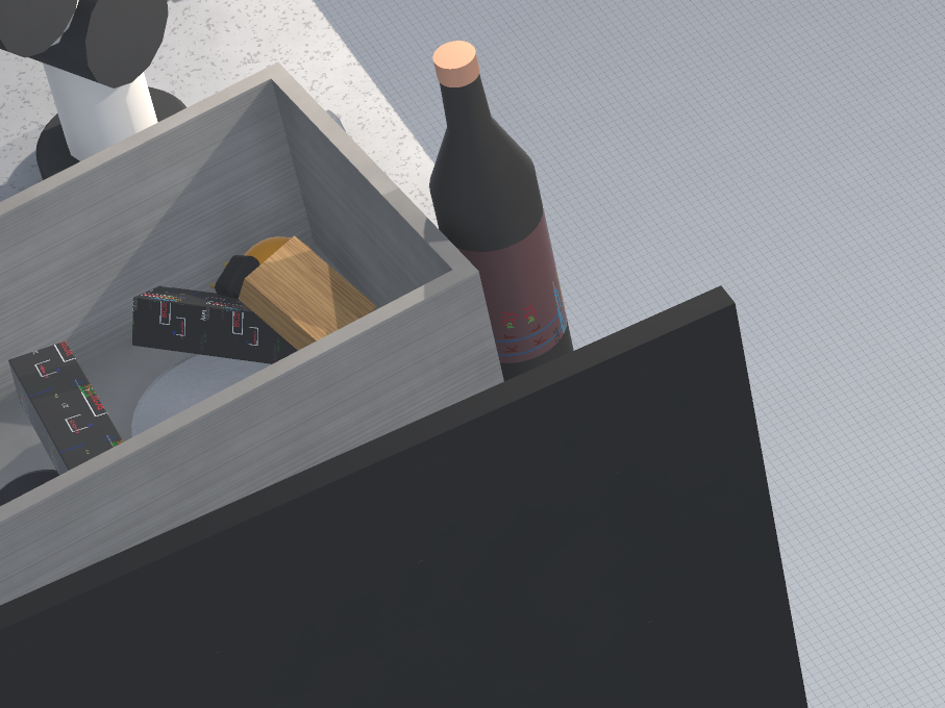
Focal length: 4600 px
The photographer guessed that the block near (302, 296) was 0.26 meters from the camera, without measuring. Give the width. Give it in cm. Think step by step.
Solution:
Depth ≈ 329.0 cm
Edges: (262, 263), (337, 328)
Size in pixels = √((337 − 262)² + (328 − 263)²) = 99 px
True size = depth × size in pixels / focal length = 329.0 × 99 / 4600 = 7.1 cm
